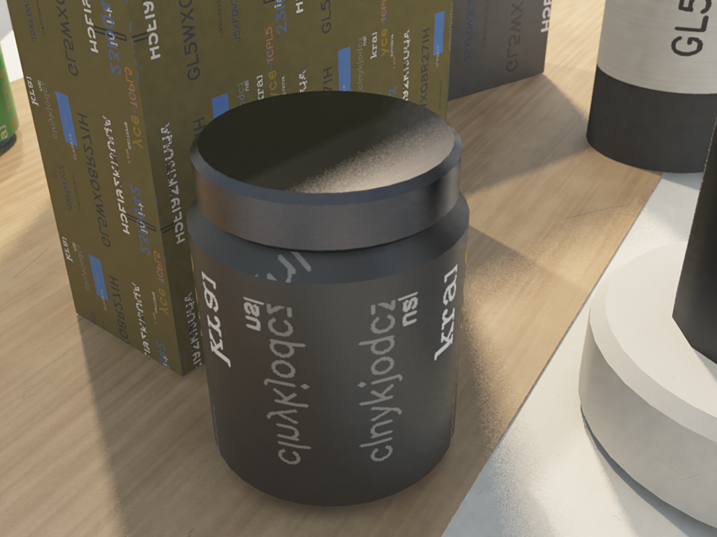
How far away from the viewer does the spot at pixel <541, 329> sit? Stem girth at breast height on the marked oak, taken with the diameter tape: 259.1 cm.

30.1 cm.

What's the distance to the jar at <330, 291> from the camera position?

18.8 cm.

